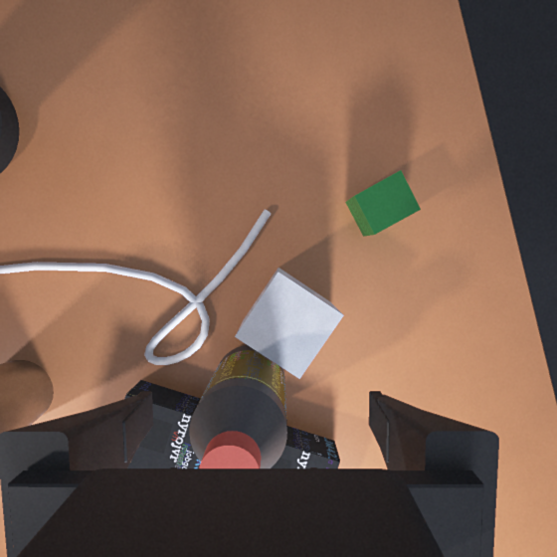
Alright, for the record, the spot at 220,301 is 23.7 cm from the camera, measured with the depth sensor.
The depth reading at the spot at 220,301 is 23.7 cm.
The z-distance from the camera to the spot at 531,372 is 24.1 cm.
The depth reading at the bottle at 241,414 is 15.7 cm.
